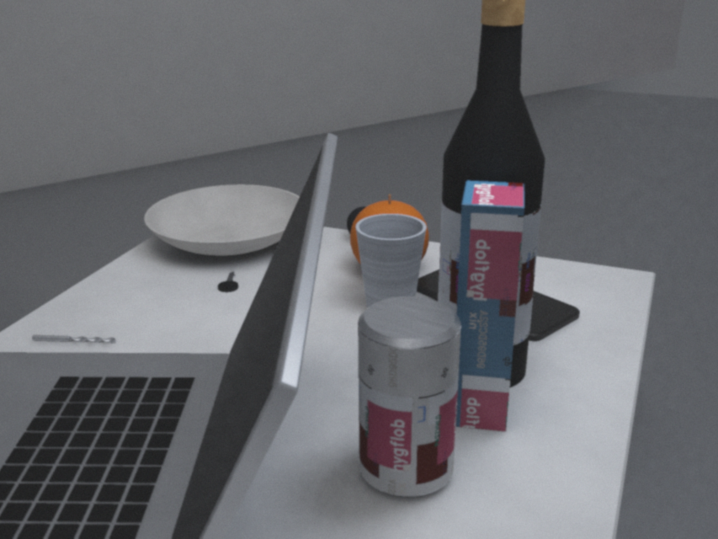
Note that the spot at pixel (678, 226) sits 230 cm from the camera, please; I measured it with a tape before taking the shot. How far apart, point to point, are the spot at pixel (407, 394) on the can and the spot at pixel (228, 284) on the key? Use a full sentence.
The Euclidean distance from the spot at pixel (407, 394) on the can to the spot at pixel (228, 284) on the key measures 29.2 cm.
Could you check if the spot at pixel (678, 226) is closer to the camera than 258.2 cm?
yes
